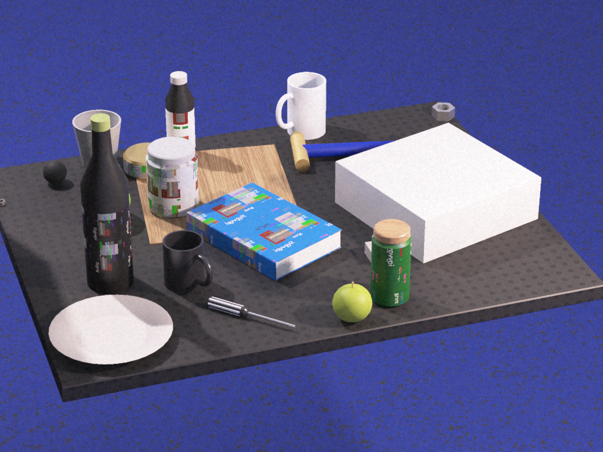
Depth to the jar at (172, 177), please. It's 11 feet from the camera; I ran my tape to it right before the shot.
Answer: 11 feet
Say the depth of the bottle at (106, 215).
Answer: about 10.1 feet
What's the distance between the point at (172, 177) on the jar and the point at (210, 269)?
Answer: about 1 foot
